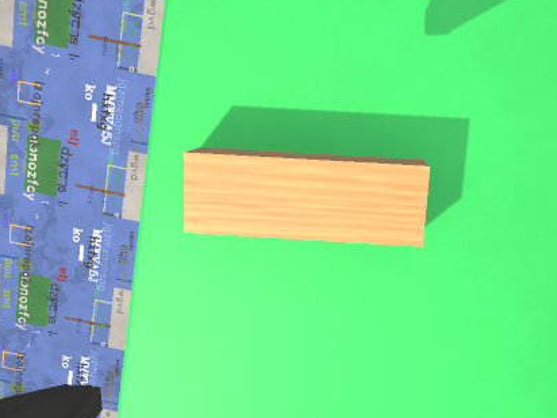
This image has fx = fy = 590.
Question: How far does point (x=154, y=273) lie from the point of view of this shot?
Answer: 25.2cm

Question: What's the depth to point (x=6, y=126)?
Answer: 119.4cm

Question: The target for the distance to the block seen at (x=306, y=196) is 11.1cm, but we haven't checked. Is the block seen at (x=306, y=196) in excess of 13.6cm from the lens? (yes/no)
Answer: yes

